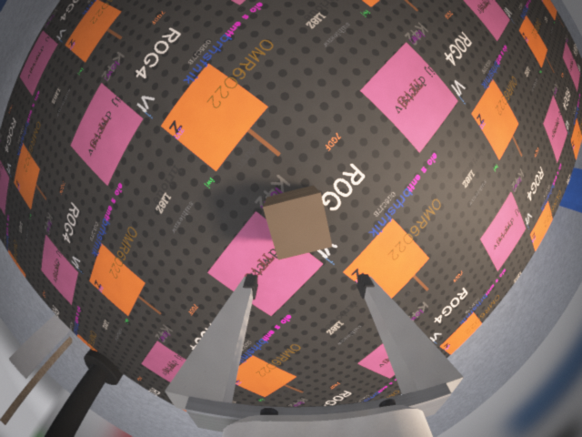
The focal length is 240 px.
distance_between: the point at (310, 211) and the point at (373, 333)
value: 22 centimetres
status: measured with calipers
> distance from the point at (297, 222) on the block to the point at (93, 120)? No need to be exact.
About 28 centimetres
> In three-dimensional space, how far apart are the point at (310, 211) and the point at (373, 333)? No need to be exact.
22 centimetres
